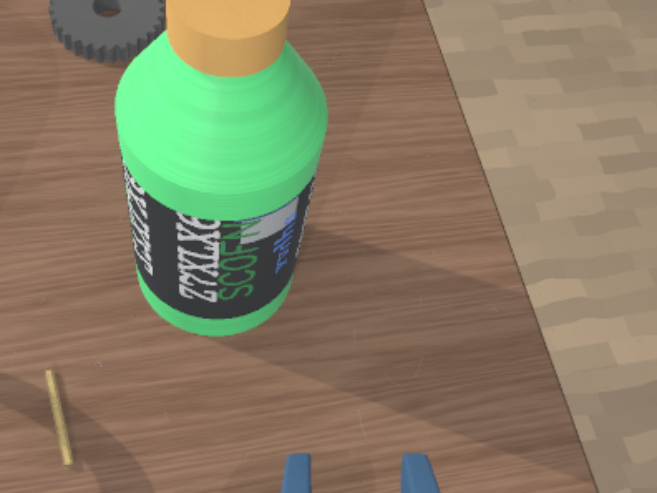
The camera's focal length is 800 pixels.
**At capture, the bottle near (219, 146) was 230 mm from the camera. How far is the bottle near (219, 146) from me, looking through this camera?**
230 mm

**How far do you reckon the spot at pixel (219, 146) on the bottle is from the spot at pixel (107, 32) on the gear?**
Around 188 mm

